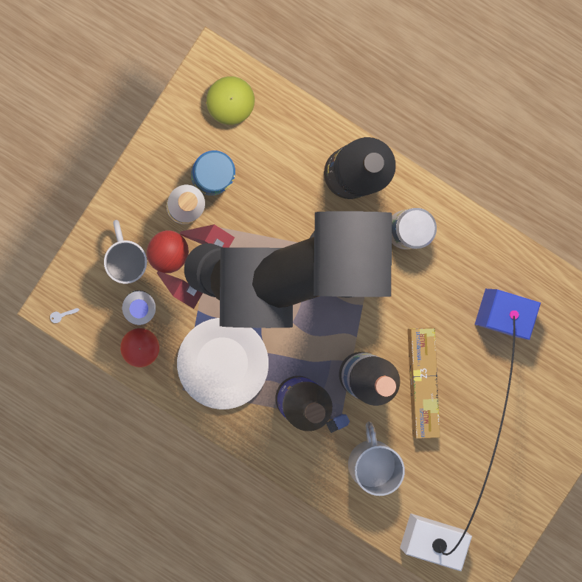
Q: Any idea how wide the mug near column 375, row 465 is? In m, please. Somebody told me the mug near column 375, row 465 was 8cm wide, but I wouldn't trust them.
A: about 0.1 m
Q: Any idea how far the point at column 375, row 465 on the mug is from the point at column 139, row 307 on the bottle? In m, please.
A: about 0.51 m
